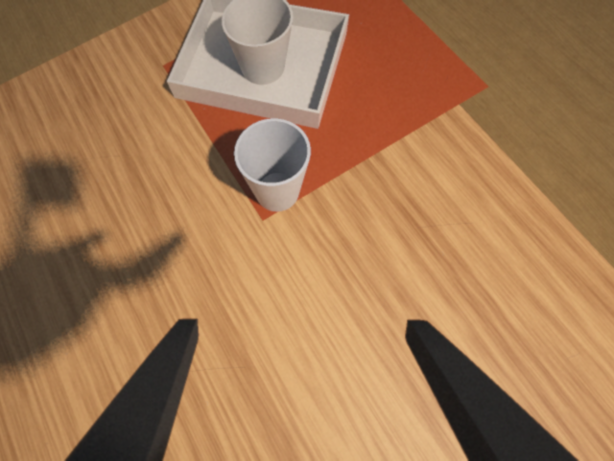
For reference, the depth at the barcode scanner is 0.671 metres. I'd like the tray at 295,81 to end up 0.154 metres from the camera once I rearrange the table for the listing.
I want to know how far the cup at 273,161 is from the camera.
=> 0.475 metres
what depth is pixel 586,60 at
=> 1.606 metres
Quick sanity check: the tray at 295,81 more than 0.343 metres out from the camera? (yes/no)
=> yes
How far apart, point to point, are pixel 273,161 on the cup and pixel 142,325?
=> 0.252 metres
